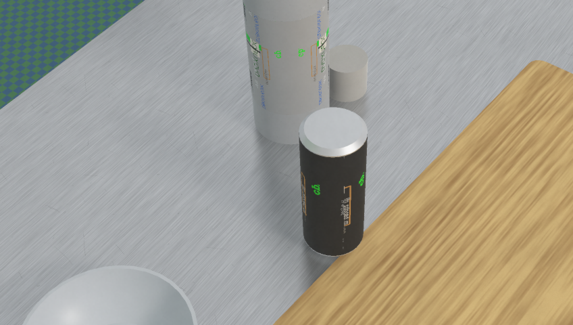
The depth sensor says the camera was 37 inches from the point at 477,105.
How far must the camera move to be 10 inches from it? 27 inches
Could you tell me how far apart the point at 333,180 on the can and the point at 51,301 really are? 10.7 inches
